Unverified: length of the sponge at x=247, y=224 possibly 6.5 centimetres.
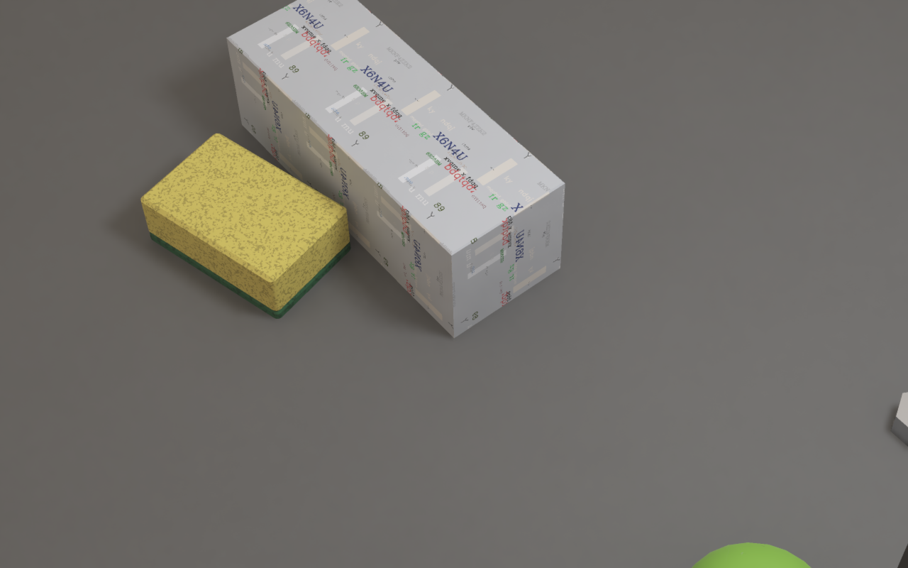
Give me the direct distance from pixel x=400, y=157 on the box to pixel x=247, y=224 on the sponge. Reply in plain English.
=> My estimate is 9 centimetres.
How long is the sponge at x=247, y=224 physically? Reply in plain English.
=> Approximately 10 centimetres.
